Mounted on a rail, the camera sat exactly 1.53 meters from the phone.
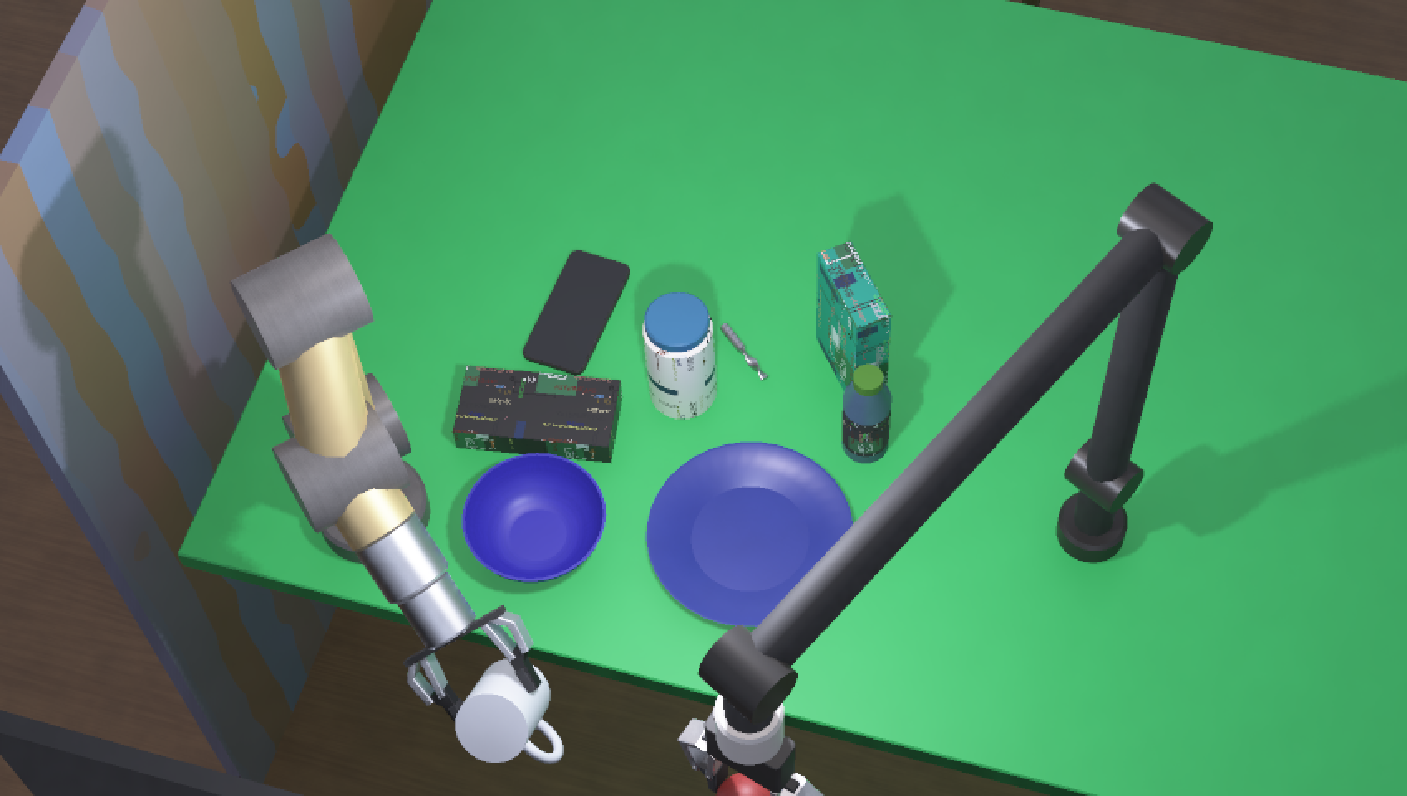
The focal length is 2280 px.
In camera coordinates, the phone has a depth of 1.53 meters.
